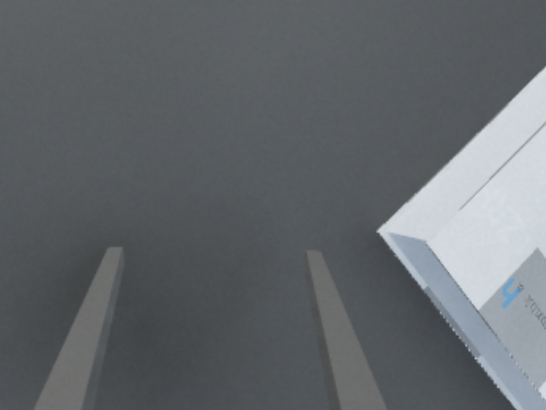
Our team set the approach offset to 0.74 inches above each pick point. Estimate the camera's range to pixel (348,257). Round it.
Roughly 6 inches.

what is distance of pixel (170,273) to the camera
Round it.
Roughly 5 inches.

